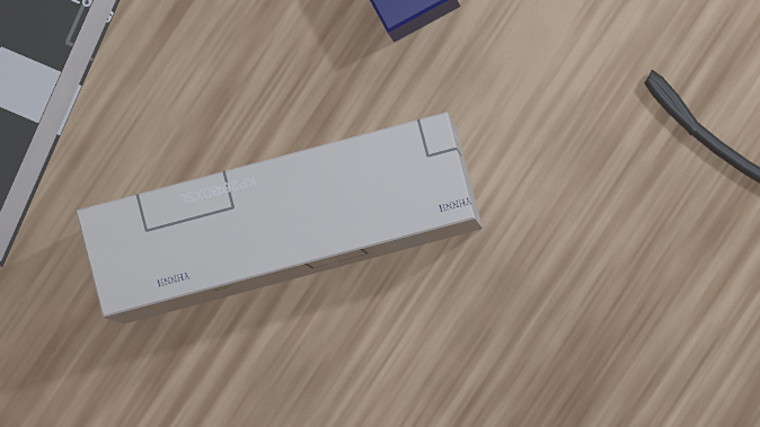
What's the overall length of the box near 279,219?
17.4 centimetres
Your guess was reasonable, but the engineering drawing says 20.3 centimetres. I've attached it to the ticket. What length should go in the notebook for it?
20.3 centimetres
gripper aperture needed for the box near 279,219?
6.2 centimetres
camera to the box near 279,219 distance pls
107.1 centimetres
